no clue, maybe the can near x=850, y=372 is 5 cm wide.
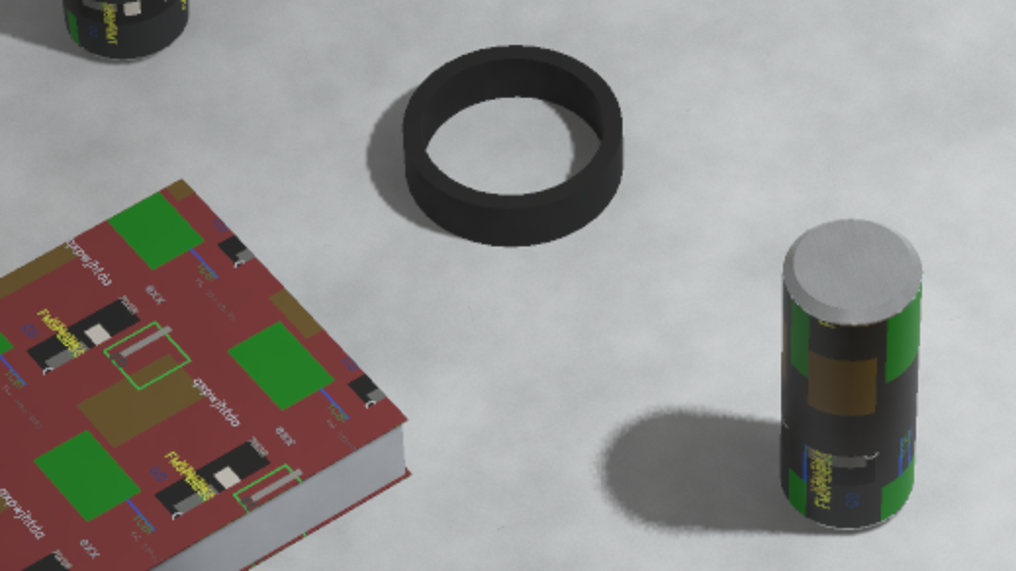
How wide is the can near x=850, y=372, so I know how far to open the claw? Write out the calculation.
Distance ≈ 217.4 cm
Opposite edges: (781, 373), (916, 375)
Size in the image = √((916 - 781)² + (375 - 373)²) = 135 px
Focal length ≈ 5670 px
Actual size = distance · size in the image / focal length = 217.4 · 135 / 5670 = 5.2 cm
